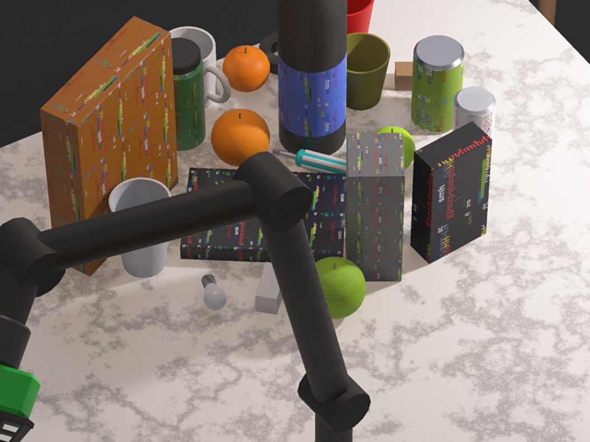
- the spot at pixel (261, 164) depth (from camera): 283 cm.
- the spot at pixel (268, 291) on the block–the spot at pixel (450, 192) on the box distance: 26 cm.
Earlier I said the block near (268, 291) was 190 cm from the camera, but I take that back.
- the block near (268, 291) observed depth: 343 cm.
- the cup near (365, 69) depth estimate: 371 cm.
